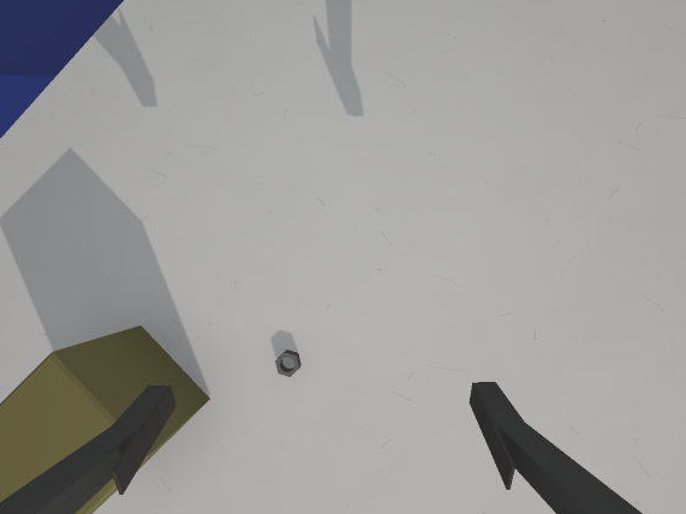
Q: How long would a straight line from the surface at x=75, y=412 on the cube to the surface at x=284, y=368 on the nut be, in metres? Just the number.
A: 0.096
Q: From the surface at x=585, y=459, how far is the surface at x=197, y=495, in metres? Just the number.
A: 0.23
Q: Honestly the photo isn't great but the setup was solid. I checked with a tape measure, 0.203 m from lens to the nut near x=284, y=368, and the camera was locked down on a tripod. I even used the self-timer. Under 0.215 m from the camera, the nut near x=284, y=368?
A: yes
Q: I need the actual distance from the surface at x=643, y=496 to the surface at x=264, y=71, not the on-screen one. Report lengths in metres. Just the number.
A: 0.335
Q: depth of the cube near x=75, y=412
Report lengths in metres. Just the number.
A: 0.149
